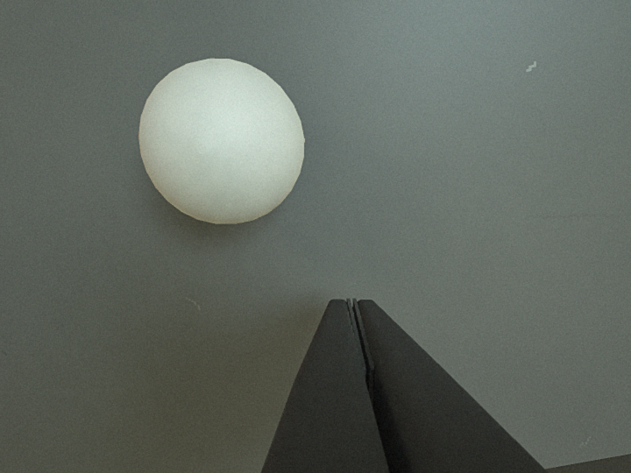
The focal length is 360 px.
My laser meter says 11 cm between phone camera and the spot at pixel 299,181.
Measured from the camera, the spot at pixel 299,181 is 11 cm away.
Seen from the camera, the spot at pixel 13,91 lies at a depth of 10 cm.
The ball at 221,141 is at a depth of 7 cm.
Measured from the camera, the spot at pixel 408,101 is 10 cm away.
